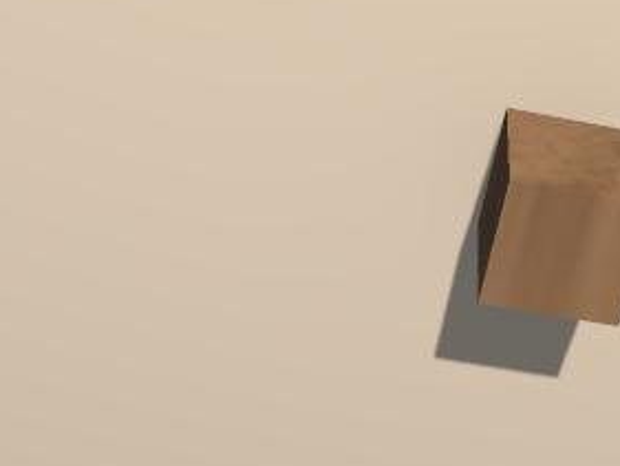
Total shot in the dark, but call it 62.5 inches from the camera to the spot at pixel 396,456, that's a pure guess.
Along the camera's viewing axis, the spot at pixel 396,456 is 9.3 inches out.
